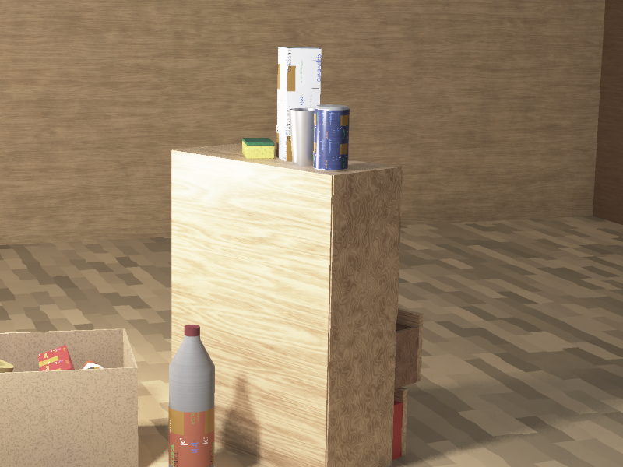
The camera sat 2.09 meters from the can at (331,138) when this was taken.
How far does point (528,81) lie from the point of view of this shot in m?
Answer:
That's 4.61 meters.
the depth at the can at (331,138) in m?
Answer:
2.09 meters.
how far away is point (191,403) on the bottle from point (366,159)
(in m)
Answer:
Straight line: 2.41 meters.
